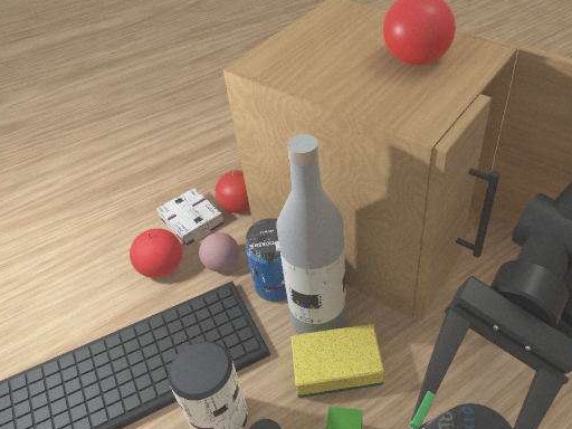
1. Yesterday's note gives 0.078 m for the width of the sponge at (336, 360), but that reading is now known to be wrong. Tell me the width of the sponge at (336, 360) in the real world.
approx. 0.073 m
